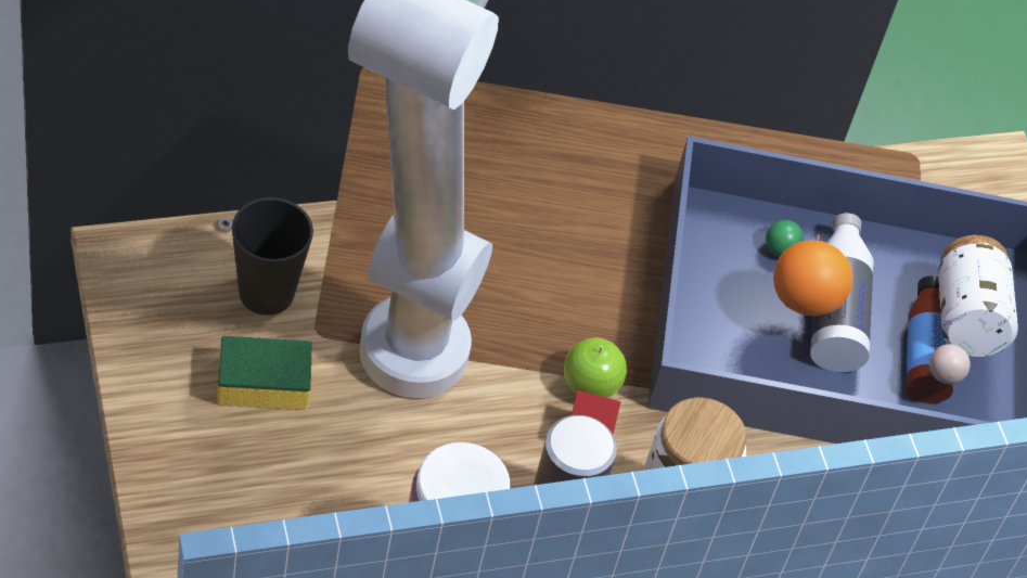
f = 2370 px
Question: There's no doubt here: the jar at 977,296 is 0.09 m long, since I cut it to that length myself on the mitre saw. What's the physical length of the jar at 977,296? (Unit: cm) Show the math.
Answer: Actual size = 9.0 cm (from the question)
No estimate is needed, so the answer is 9.0 cm.
